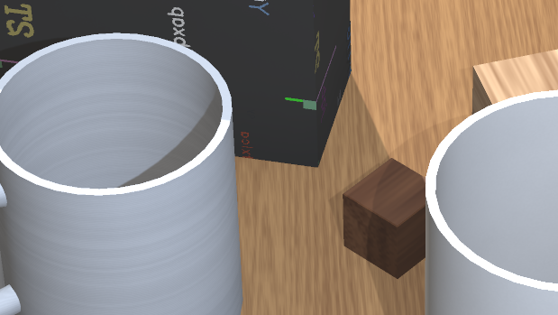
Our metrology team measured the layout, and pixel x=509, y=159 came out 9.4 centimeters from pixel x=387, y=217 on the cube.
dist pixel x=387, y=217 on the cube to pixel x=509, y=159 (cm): 9.4
